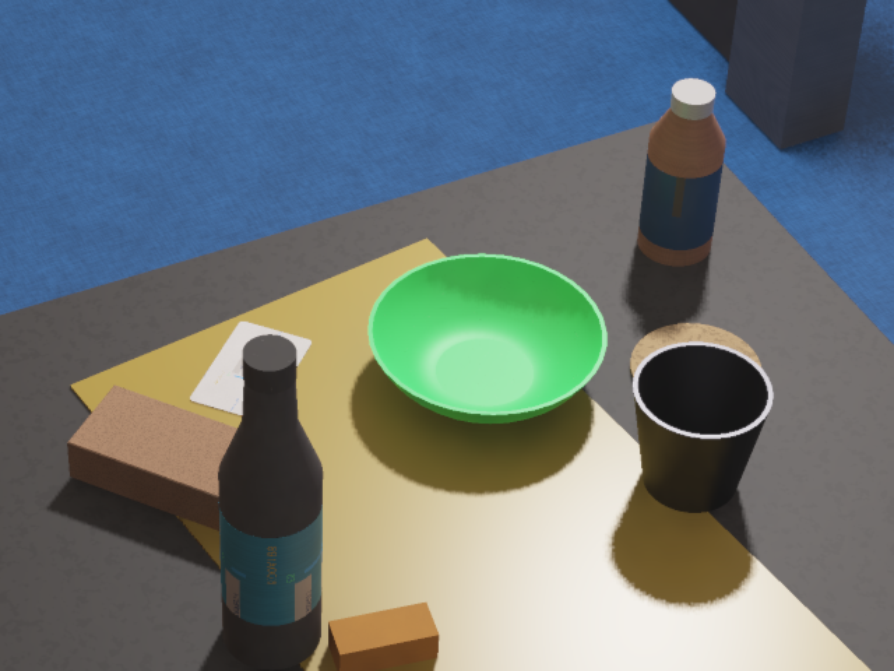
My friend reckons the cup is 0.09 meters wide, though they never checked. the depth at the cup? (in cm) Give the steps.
True size ≈ 8.2 cm
Opposite edges: (634, 400), (752, 450)
Size in the image = √((752 − 634)² + (450 − 400)²) = 128 px
Focal length ≈ 2560 px
Depth = focal length × true size ÷ size in the image = 2560 × 8.2 ÷ 128 = 164.0 cm
